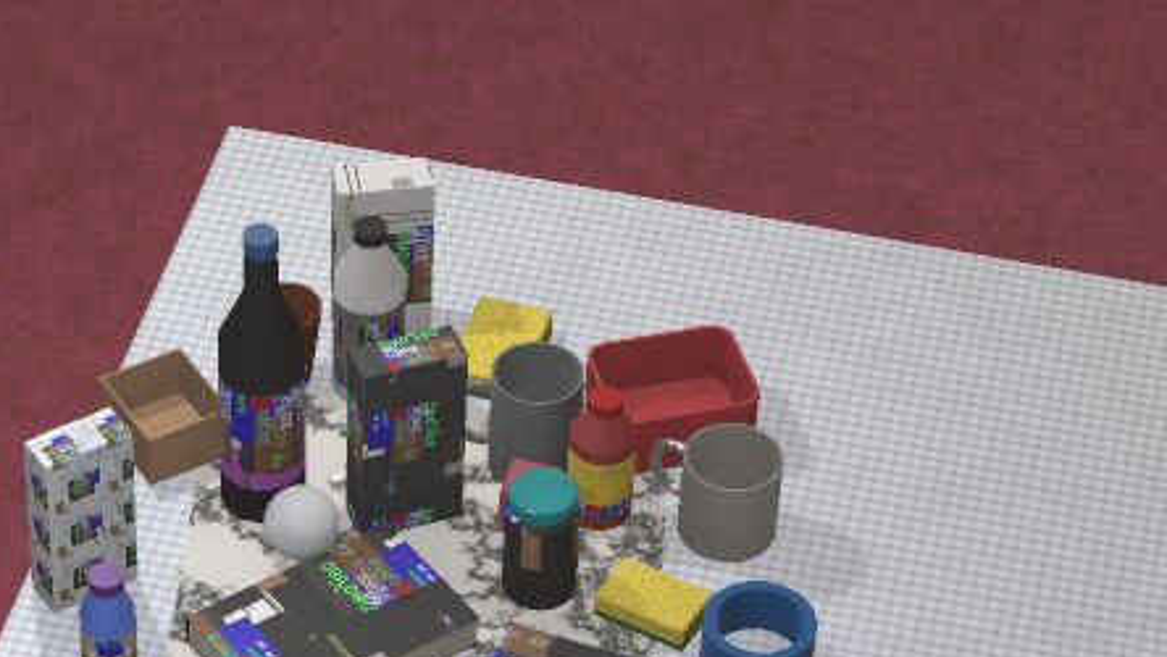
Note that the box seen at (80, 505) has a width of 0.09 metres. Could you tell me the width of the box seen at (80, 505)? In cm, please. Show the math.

Real size ≈ 9.0 cm, as given
No estimate is needed, so the answer is 9.0 cm.
